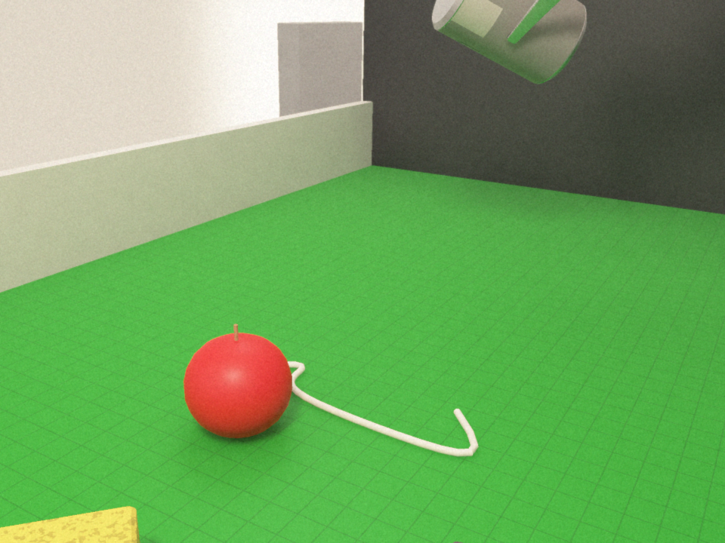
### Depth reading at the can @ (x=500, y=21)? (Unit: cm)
57.2cm

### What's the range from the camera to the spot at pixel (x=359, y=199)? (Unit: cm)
100.9cm

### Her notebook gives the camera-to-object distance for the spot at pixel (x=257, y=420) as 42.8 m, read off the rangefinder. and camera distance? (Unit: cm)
42.8 m can't be right. It looks like about 42.8cm.

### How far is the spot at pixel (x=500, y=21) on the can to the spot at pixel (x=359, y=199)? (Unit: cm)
46.2cm

